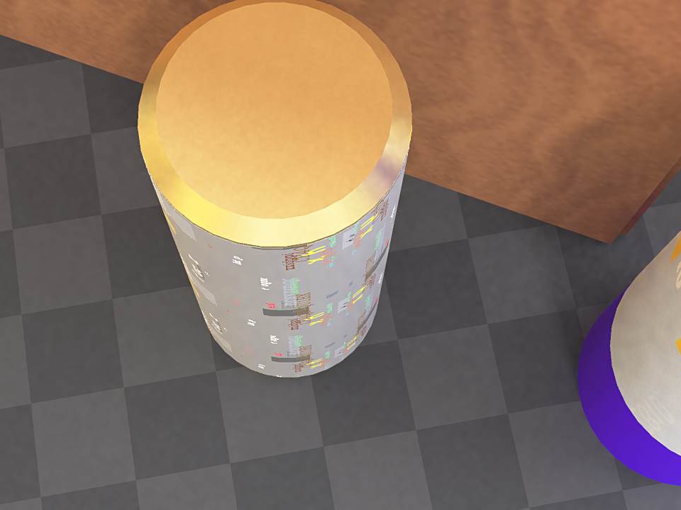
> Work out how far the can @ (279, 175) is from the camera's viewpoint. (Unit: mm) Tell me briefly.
Somewhere near 214 millimeters.
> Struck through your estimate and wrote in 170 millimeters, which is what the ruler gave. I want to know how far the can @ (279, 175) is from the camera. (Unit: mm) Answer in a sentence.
It's 170 millimeters, as stated.
